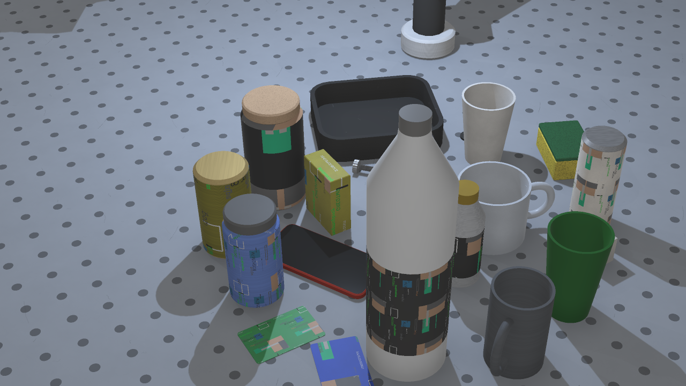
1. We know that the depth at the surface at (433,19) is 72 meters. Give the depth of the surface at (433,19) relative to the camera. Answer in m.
About 1.509 meters, going by the photo. Is 72 meters a typo?
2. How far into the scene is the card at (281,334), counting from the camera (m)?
I'd estimate 1.052 meters.
